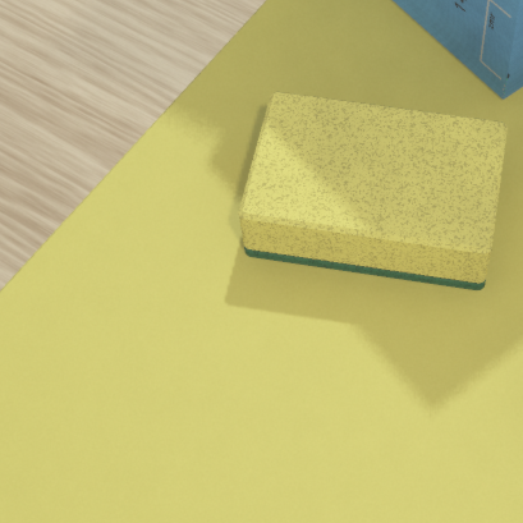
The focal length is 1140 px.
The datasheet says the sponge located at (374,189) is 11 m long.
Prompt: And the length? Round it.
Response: I think there's been a mix-up: it looks like 11 cm, not 11 m.

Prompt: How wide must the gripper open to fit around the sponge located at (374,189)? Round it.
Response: 8 cm.

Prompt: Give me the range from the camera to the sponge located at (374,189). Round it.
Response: 52 cm.

